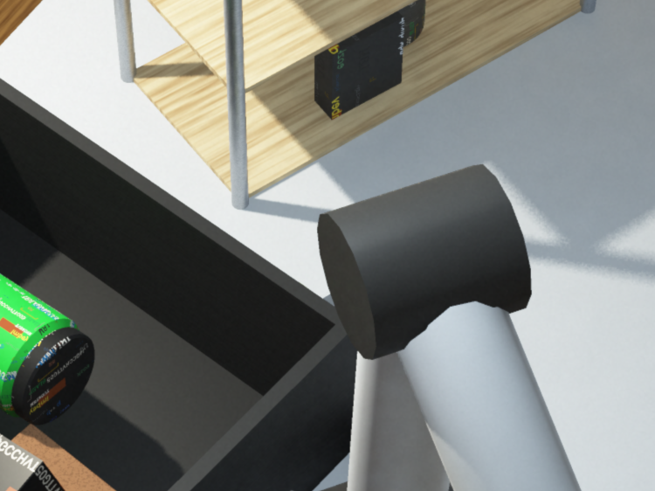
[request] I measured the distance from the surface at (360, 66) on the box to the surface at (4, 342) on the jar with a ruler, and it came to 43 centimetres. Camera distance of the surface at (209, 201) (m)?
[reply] Relative to the camera, the surface at (209, 201) sits at a depth of 2.06m.
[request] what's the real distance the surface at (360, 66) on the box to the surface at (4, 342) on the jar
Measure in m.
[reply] In the real scene, the surface at (360, 66) on the box and the surface at (4, 342) on the jar are separated by 0.43m, point to point.
